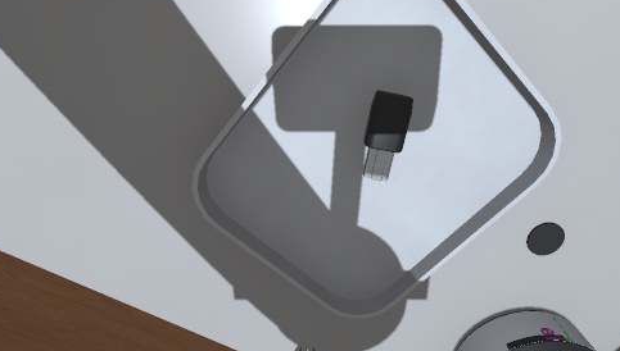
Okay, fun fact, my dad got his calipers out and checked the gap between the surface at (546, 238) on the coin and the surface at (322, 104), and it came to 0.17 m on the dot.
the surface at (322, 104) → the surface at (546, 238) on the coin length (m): 0.17
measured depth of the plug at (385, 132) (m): 0.2
